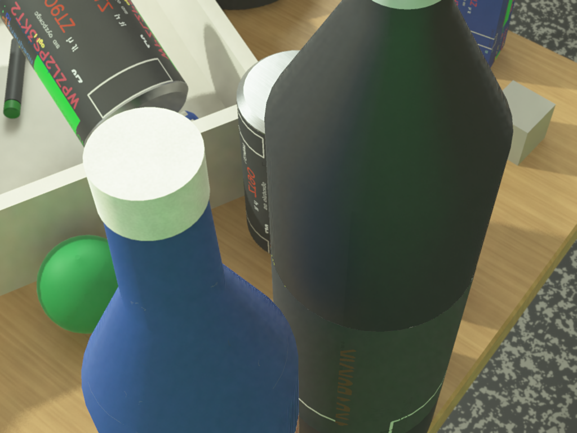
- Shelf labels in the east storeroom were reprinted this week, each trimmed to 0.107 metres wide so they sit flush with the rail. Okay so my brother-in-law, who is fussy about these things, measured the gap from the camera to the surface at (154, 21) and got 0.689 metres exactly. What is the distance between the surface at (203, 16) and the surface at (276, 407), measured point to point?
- 0.356 metres
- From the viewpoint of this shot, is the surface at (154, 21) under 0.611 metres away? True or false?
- false
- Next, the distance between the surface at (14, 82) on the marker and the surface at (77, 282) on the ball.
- 0.209 metres
